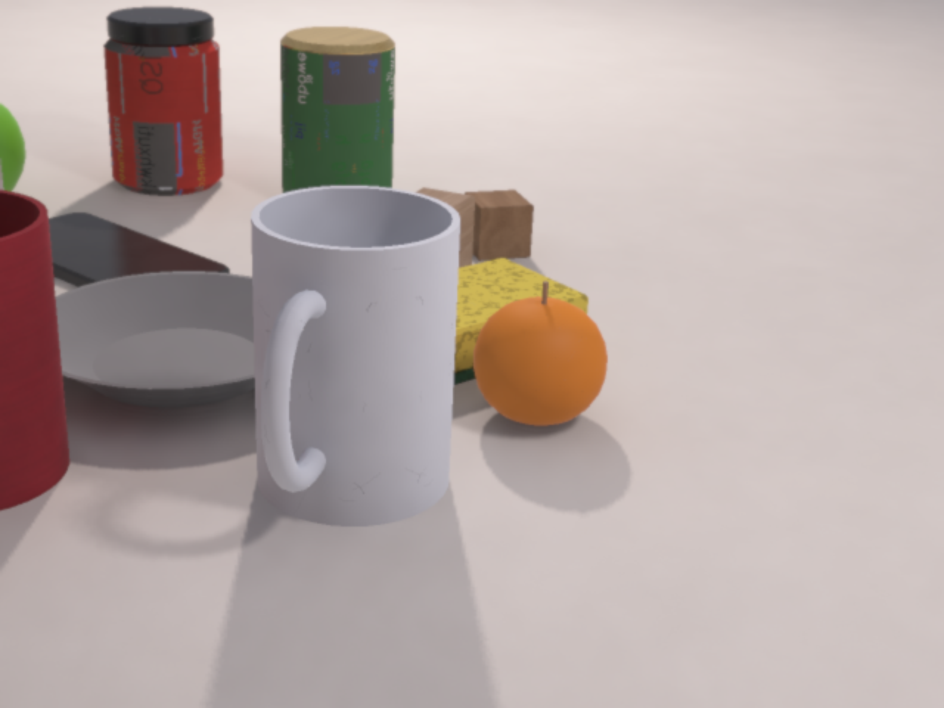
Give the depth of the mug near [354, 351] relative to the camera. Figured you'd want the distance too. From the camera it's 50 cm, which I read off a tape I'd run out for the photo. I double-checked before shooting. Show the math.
Depth ~ 50.0 cm (as stated)
Answer: 50.0 cm
